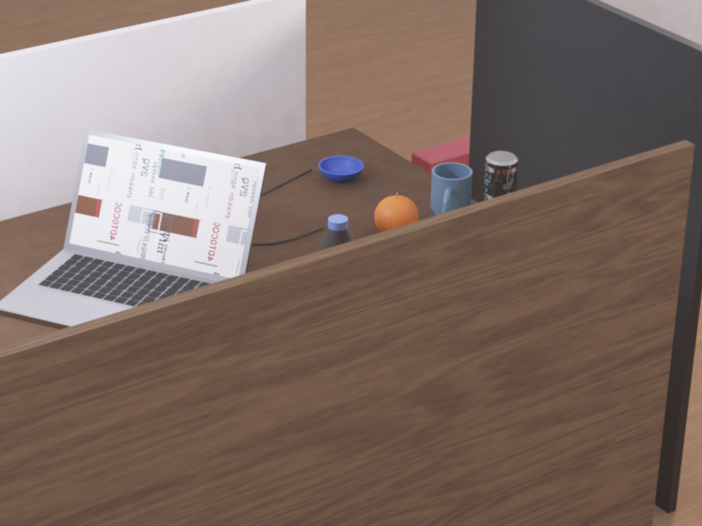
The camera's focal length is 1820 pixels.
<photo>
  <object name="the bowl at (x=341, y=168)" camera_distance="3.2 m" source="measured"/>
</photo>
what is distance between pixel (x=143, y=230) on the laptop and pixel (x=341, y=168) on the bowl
Around 0.47 m
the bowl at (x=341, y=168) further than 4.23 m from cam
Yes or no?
No
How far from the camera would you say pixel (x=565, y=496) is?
Around 2.79 m
